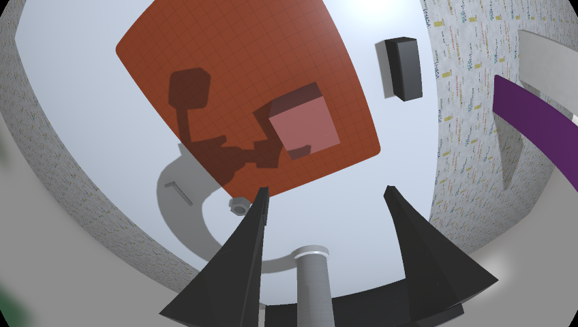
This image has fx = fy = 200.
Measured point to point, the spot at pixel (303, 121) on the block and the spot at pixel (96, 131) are 0.384m apart.
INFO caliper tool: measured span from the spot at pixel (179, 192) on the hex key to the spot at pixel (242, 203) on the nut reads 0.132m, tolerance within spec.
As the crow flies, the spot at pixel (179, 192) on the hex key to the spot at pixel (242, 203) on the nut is 0.132m.
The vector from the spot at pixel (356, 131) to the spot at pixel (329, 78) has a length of 0.091m.
